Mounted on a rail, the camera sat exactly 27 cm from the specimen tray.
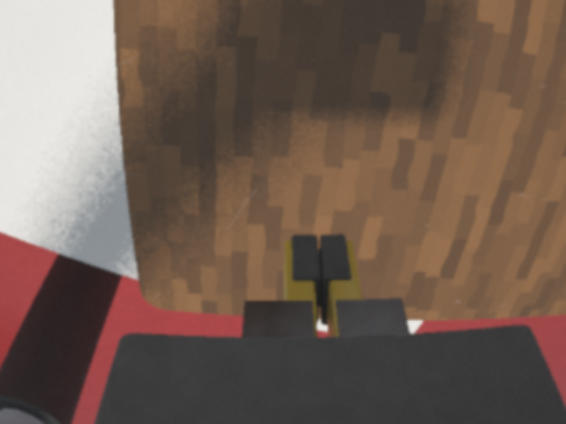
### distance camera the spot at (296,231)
Approx. 28.2 cm.

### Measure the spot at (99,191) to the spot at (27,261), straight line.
Approx. 129.3 cm.

